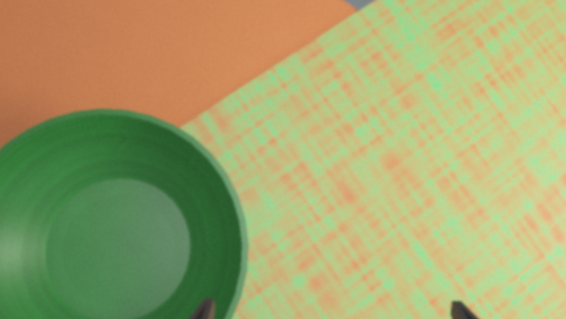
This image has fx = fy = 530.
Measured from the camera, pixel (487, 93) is 301 mm away.
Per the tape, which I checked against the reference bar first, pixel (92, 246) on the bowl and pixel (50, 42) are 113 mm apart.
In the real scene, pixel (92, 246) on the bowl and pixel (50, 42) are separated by 113 mm, point to point.
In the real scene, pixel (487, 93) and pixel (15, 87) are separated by 262 mm, point to point.
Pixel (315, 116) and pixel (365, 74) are 38 mm apart.
